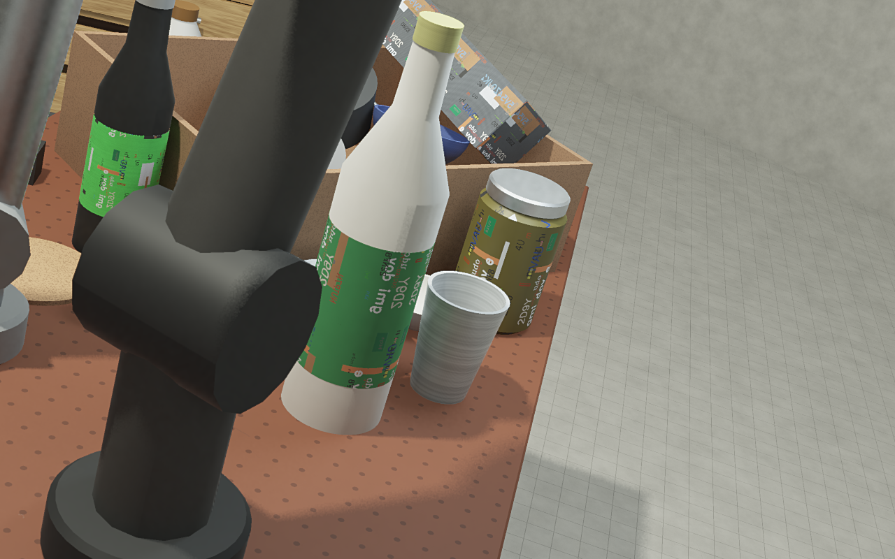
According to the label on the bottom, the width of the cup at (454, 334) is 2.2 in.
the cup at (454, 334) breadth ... 2.2 in
